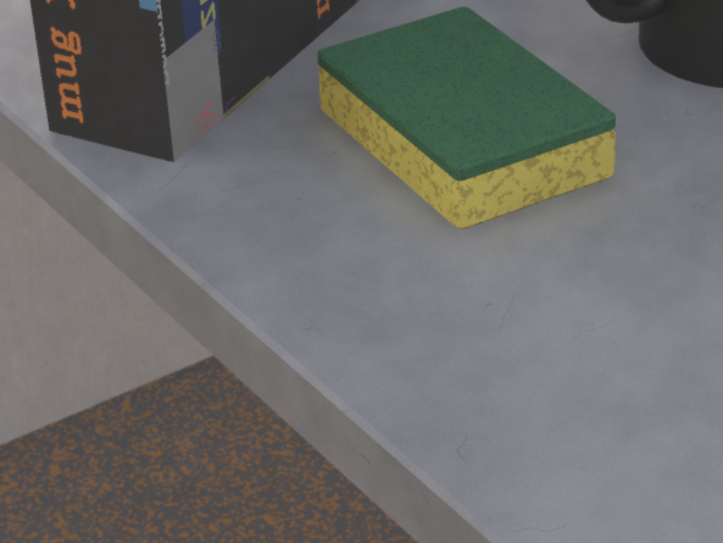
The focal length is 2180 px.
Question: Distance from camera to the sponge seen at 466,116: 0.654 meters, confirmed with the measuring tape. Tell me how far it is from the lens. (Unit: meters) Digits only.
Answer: 0.654

